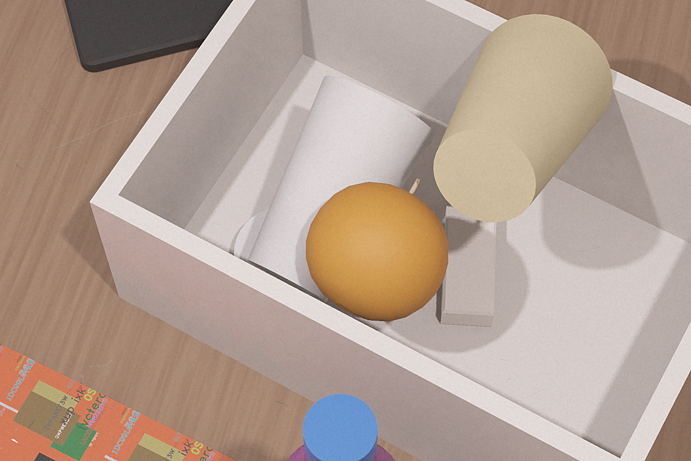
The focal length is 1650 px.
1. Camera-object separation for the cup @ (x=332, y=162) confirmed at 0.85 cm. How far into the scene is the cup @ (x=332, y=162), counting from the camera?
0.85 cm can't be right. It looks like about 0.85m.
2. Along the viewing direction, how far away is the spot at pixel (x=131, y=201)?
About 0.85m.
